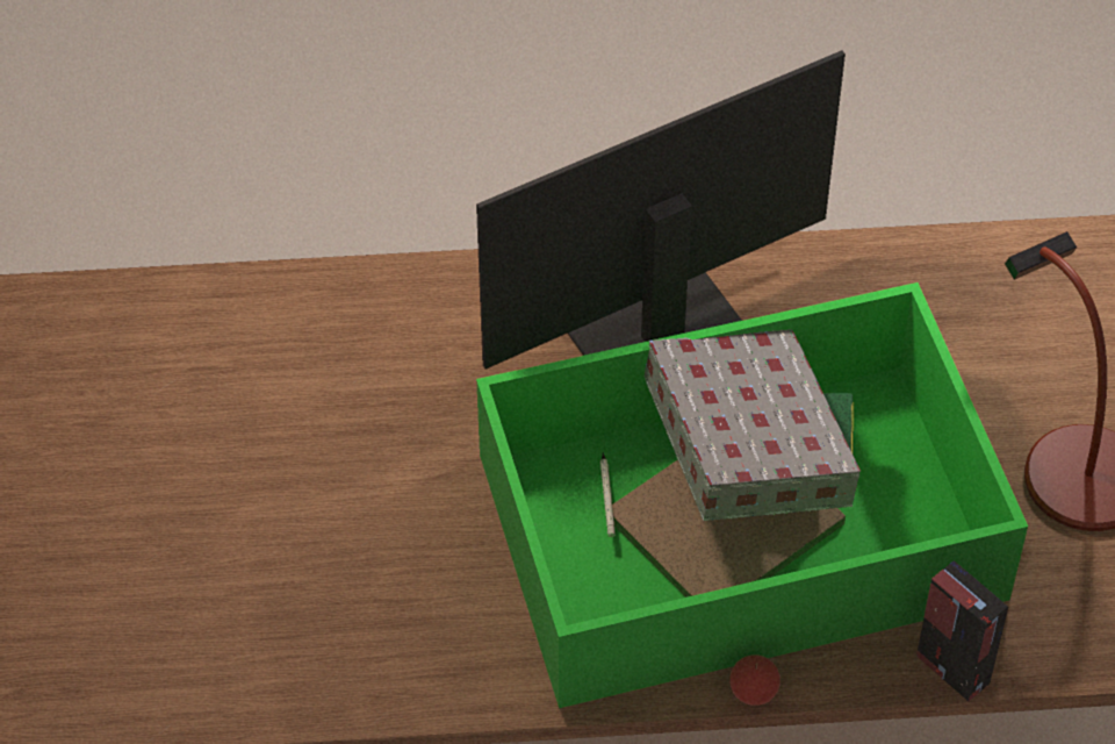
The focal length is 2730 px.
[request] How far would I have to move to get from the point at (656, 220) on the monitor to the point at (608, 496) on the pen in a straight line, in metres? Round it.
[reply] 0.4 m
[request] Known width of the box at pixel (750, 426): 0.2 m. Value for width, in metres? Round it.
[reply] 0.2 m
